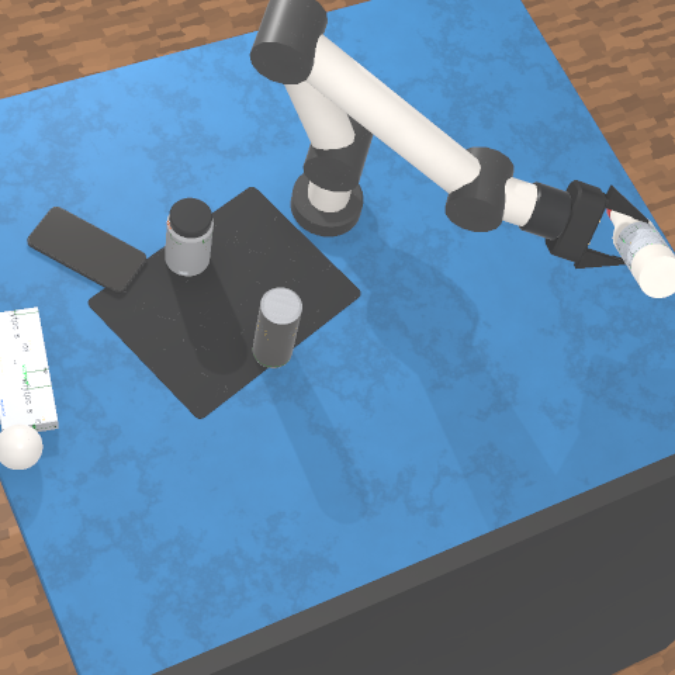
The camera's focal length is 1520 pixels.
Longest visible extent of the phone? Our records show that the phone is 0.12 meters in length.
0.12 meters
